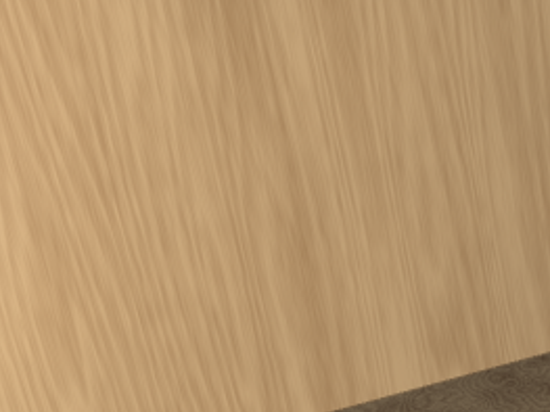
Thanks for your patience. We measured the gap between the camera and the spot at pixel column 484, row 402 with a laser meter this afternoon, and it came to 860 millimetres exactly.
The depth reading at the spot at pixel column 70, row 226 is 357 millimetres.
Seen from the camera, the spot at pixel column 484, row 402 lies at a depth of 860 millimetres.
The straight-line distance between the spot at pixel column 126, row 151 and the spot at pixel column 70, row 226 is 34 millimetres.
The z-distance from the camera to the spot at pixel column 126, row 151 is 356 millimetres.
